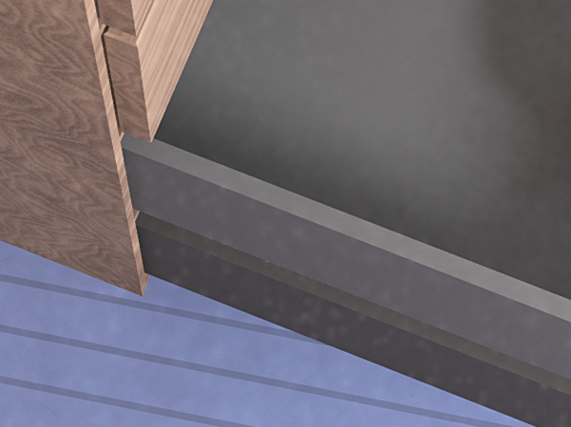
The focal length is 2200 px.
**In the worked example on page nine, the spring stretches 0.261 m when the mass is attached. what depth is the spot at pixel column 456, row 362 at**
0.969 m.

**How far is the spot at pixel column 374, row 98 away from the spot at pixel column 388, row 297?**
0.092 m.

